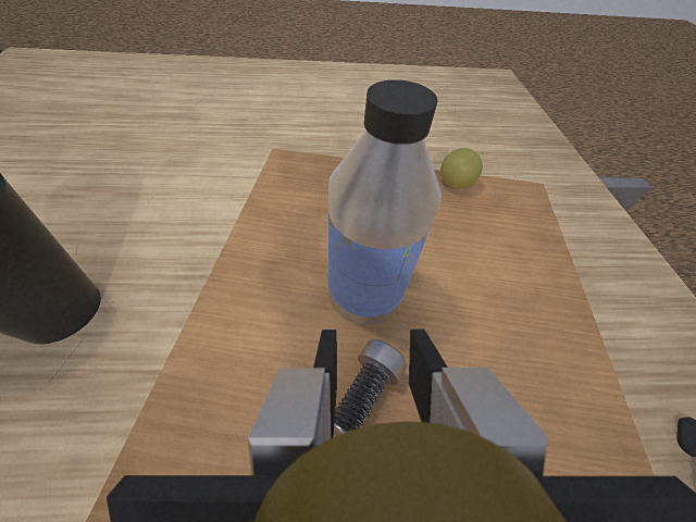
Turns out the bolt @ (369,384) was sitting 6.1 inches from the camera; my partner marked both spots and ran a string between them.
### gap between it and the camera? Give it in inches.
6.1 inches

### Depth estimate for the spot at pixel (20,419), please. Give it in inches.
6.1 inches

